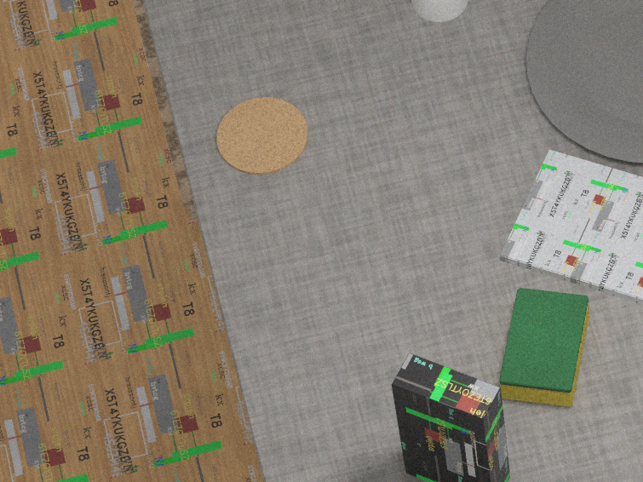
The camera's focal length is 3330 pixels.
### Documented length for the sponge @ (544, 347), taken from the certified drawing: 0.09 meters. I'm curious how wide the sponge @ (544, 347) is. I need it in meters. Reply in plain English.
The sponge @ (544, 347) has a width of 0.06 meters.

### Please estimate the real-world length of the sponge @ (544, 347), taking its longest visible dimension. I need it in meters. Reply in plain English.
The true length of the sponge @ (544, 347), not its pixel size, is 0.09 meters.

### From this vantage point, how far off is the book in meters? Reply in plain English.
The distance between the lens and the book is 2.62 meters.

